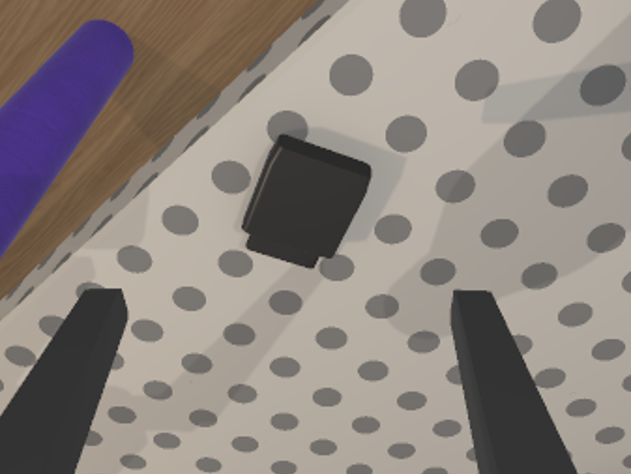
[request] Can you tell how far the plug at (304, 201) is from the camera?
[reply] Depth: 176 mm.
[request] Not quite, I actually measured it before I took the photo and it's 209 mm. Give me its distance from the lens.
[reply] It's 209 mm.
